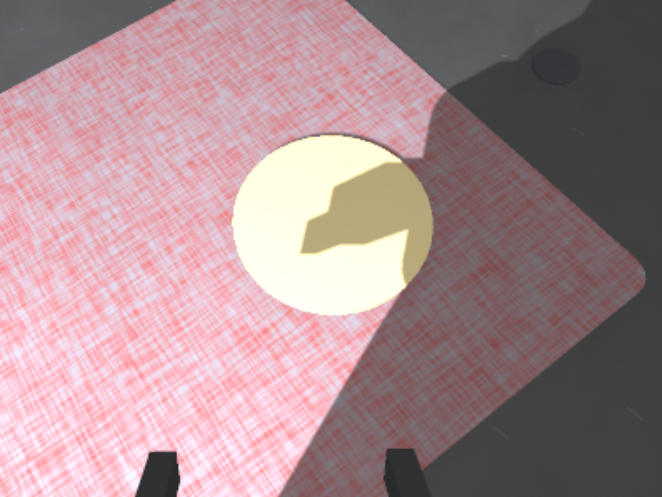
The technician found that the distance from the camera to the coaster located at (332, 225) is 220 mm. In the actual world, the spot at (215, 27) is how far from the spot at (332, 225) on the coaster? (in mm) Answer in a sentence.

In the real scene, the spot at (332, 225) on the coaster and the spot at (215, 27) are separated by 149 mm, point to point.

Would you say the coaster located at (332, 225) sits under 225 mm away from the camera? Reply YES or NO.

YES

